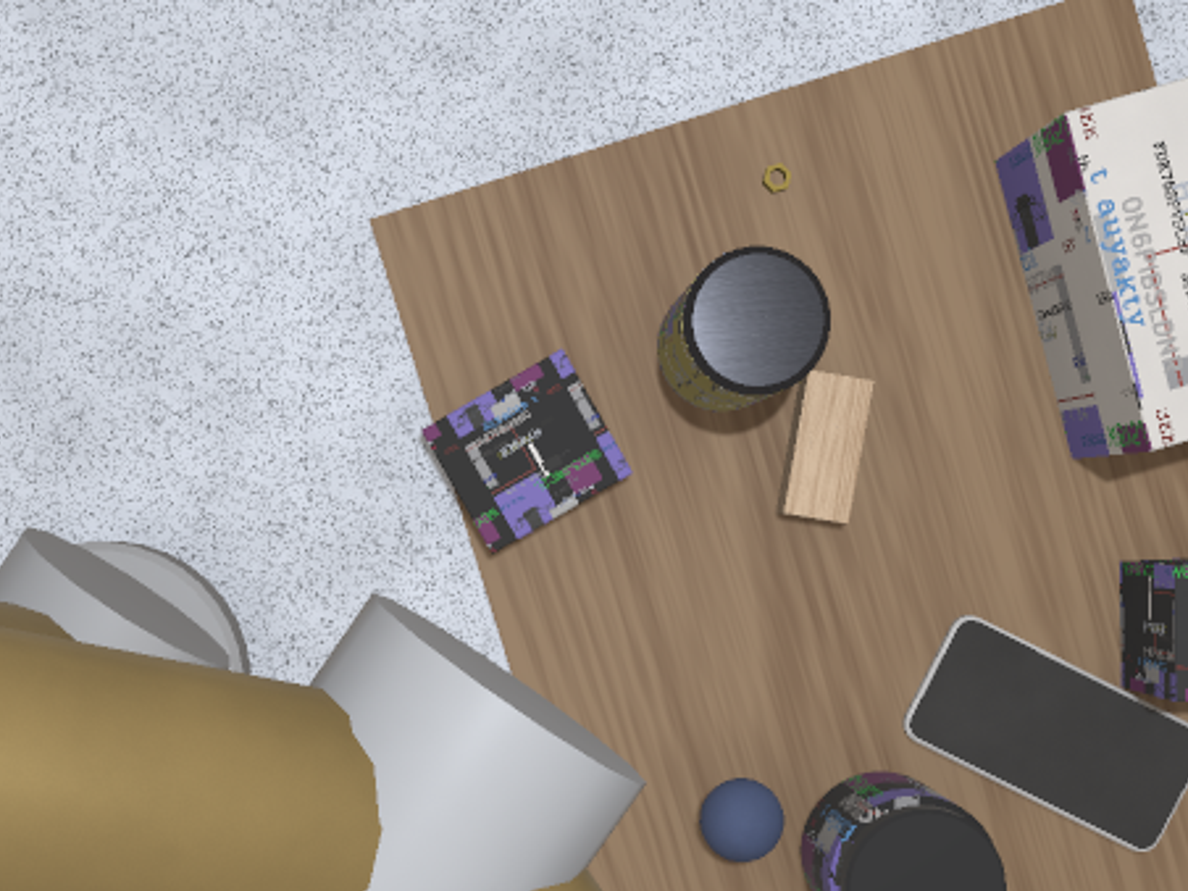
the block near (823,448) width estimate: 37 millimetres
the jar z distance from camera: 782 millimetres
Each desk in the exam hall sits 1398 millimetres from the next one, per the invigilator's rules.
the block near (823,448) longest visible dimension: 71 millimetres
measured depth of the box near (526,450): 840 millimetres
